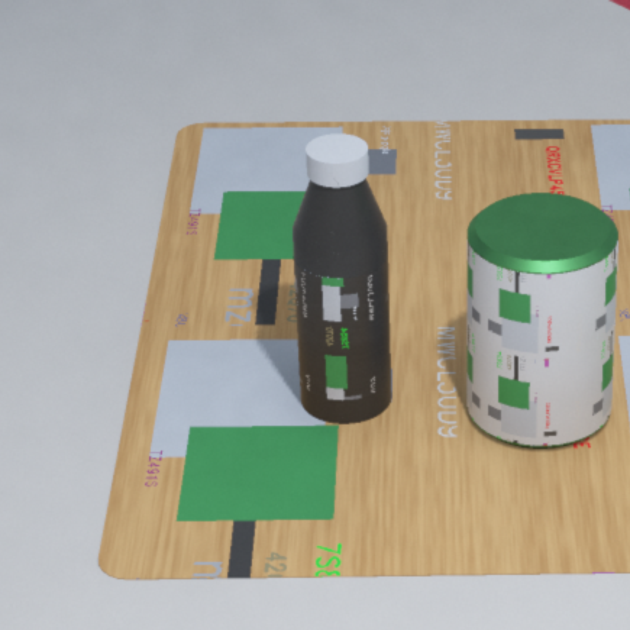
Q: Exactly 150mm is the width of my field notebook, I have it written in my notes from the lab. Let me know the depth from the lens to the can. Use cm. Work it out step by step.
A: True size ≈ 7.3 cm
Edges: (467, 320), (614, 320)
Apparent size = 614 - 467 = 147 px
Focal length ≈ 2320 px
Depth = focal length × true size / apparent size = 2320 × 7.3 / 147 = 115.2 cm
